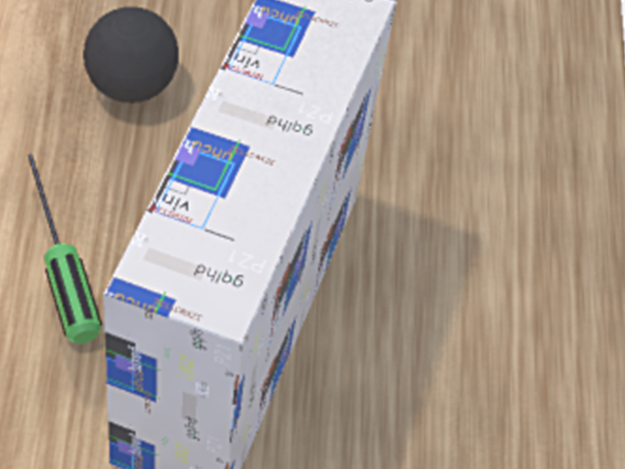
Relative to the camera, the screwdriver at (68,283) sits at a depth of 840 millimetres.
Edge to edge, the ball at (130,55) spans 54 millimetres.
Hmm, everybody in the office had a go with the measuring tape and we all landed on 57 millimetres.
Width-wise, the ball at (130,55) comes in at 57 millimetres.
